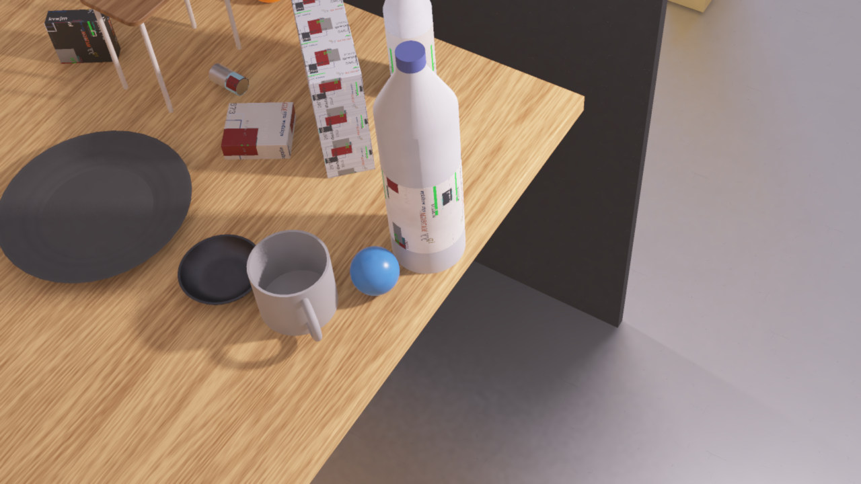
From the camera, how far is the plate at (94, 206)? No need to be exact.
5 ft

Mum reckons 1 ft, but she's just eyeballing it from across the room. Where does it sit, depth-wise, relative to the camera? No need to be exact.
5 ft

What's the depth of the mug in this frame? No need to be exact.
4 ft

